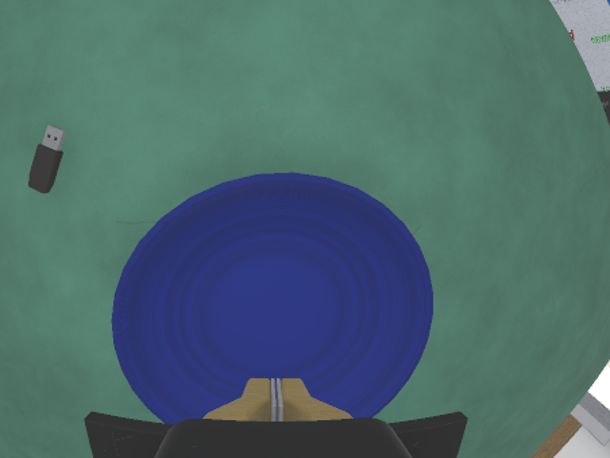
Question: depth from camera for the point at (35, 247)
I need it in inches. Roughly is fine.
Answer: 6 inches

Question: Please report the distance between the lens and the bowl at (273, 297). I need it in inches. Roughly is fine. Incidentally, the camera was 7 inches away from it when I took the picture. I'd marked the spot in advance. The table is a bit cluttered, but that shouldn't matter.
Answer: 7 inches

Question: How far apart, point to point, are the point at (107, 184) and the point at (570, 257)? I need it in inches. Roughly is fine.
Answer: 15 inches

